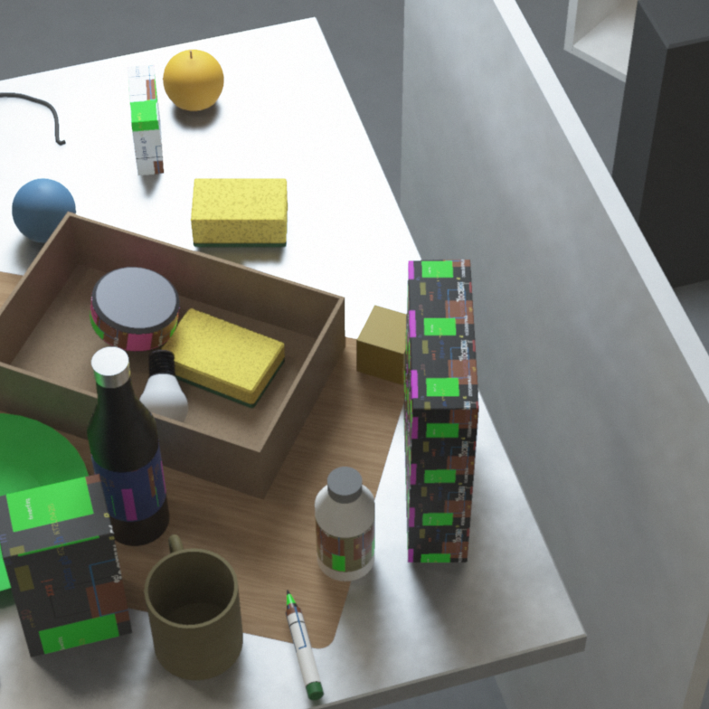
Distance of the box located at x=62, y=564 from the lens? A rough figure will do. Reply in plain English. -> It's 5 feet away.
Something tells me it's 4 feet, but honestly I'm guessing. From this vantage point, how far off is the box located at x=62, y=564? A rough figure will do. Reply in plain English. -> Around 5 feet.
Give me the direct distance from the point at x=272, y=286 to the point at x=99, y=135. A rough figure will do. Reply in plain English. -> Approximately 1 foot.
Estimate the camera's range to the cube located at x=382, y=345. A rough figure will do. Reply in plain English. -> Around 6 feet.
